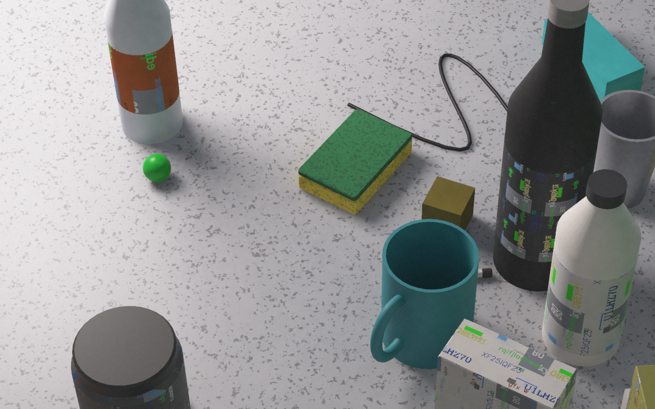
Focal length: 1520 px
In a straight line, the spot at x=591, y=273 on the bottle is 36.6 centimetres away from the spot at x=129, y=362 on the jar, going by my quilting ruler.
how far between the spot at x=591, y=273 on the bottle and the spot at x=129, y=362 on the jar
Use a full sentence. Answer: Between the spot at x=591, y=273 on the bottle and the spot at x=129, y=362 on the jar, the distance is 36.6 centimetres.
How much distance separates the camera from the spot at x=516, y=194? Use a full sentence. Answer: The spot at x=516, y=194 sits 126.2 centimetres from the camera.
